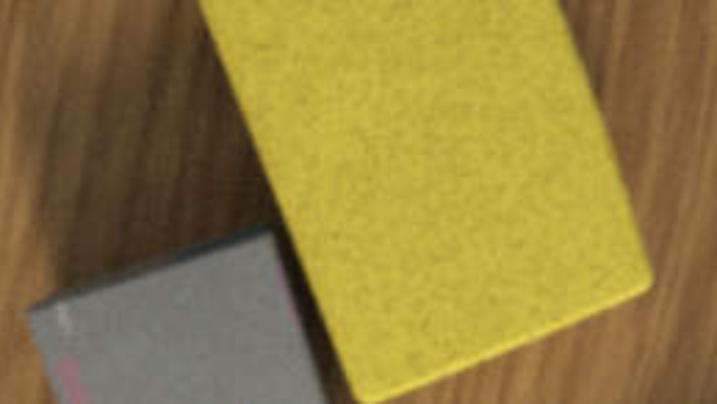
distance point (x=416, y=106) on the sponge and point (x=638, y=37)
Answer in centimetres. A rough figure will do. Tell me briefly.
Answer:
~7cm
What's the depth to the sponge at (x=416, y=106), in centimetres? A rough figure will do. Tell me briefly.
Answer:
Roughly 18cm from the viewpoint.
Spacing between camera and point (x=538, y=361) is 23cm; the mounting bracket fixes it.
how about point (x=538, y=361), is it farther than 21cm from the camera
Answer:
yes
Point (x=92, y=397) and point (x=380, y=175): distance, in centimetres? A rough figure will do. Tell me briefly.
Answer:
It comes to 8cm.
